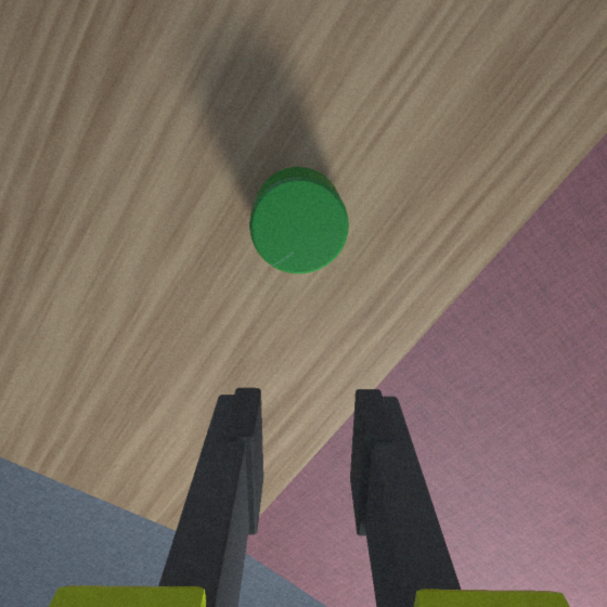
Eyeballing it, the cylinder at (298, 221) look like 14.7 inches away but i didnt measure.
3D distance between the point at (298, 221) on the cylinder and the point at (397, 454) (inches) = 3.7
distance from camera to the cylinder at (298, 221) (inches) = 6.1
